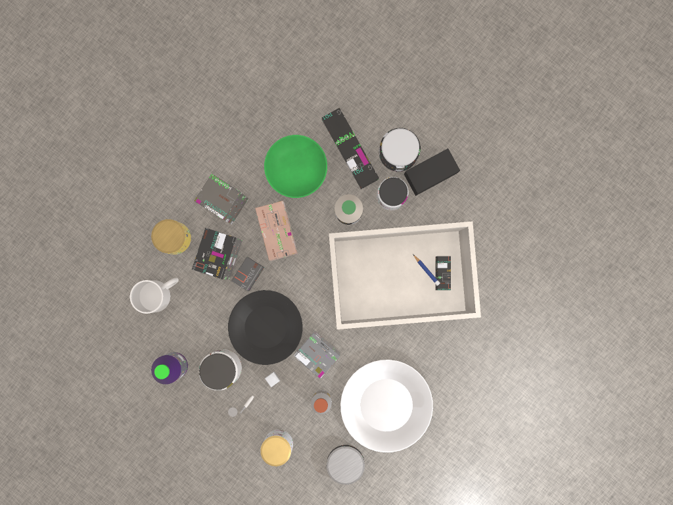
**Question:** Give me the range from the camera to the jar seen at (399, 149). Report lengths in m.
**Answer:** The camera is 2.71 metres from the jar seen at (399, 149).

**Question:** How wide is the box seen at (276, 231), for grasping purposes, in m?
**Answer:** My estimate is 0.06 metres.

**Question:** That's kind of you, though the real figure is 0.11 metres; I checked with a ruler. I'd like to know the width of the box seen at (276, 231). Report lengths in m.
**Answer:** 0.11 metres wide.

